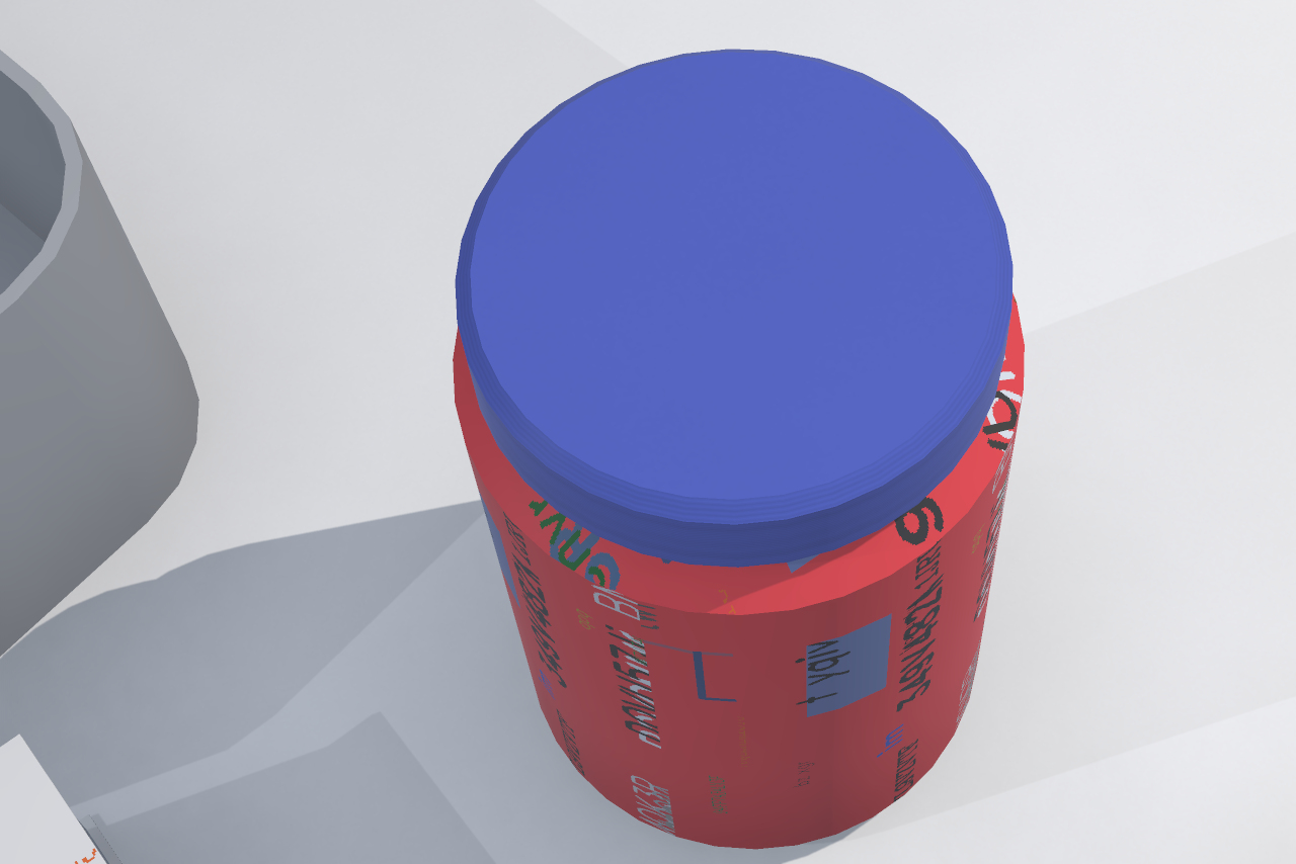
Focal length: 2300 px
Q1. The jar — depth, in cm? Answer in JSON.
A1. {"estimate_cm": 24.8}

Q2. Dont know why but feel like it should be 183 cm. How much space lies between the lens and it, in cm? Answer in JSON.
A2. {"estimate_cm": 24.8}

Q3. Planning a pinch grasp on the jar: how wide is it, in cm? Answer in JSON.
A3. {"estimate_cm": 6.4}

